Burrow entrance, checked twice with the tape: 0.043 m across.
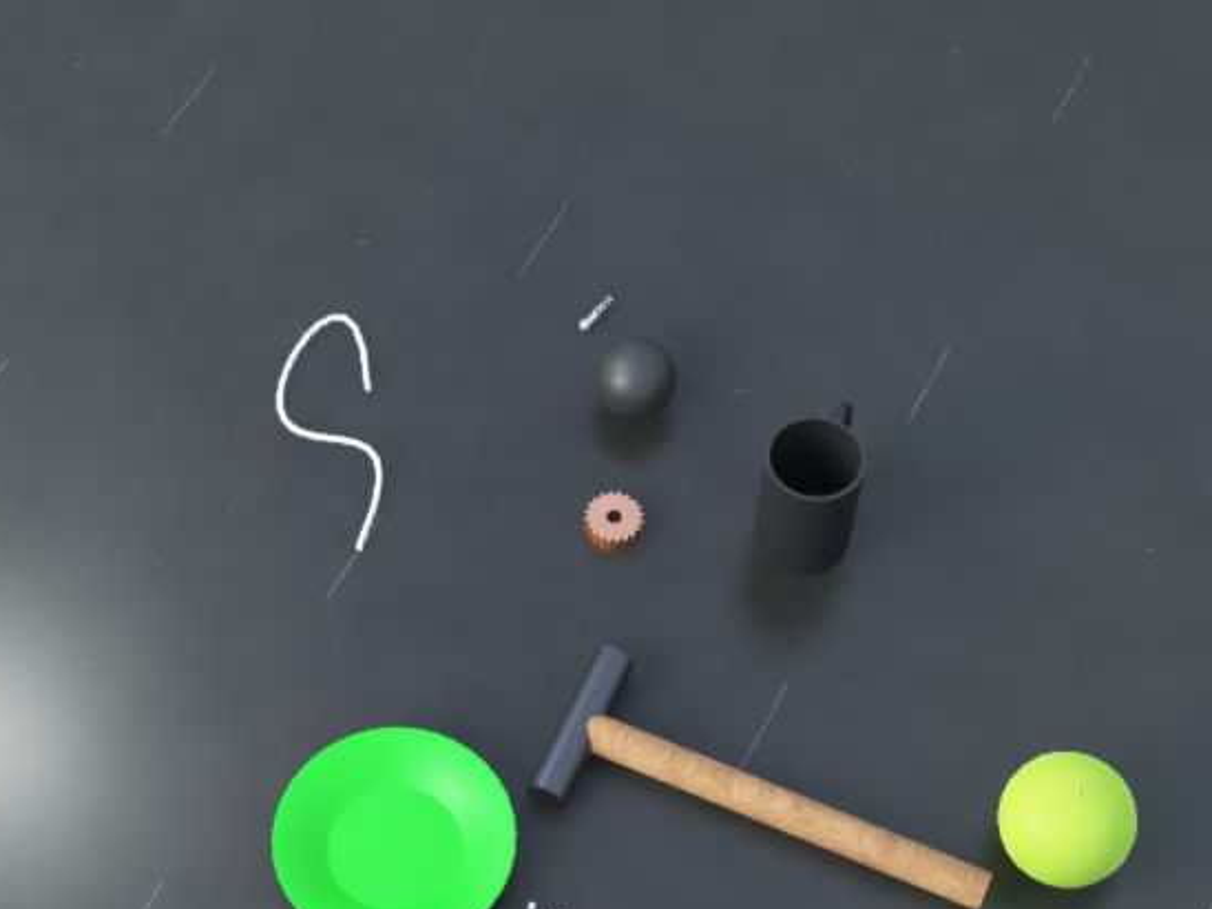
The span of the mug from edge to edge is 0.06 m.
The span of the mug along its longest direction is 0.11 m.
